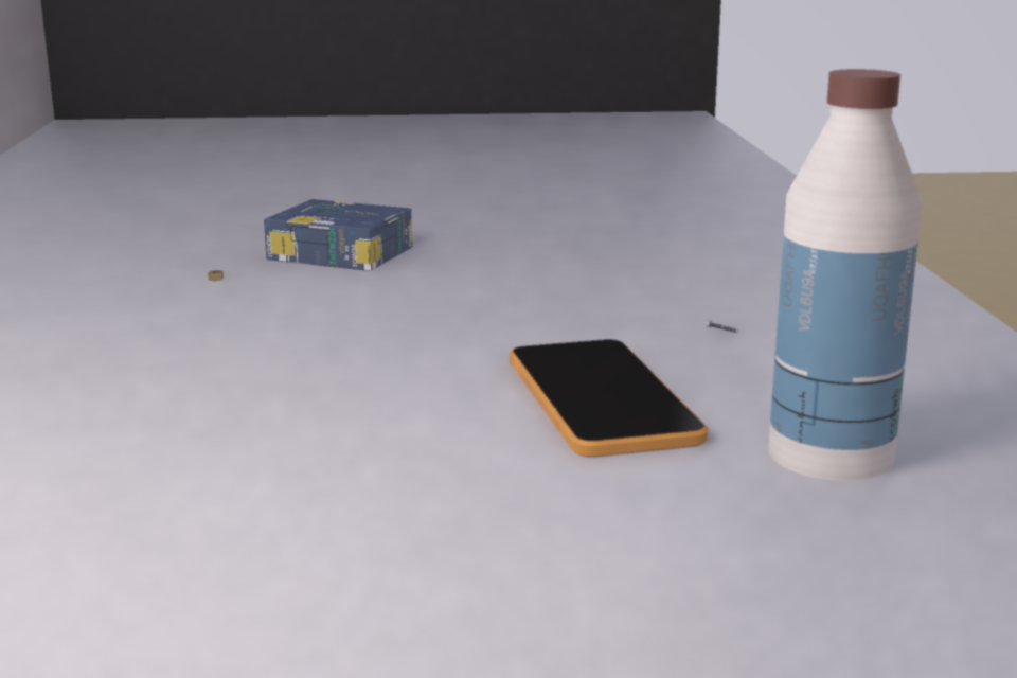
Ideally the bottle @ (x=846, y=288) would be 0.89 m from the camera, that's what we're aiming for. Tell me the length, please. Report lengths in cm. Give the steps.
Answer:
Depth ≈ 56.7 cm
Opposite edges: (831, 479), (865, 68)
Apparent span = sqrt((865 - 831)^2 + (479 - 68)^2) = 412 px
Focal length ≈ 1290 px
Real span = depth * apparent span / focal length = 56.7 * 412 / 1290 = 18.1 cm
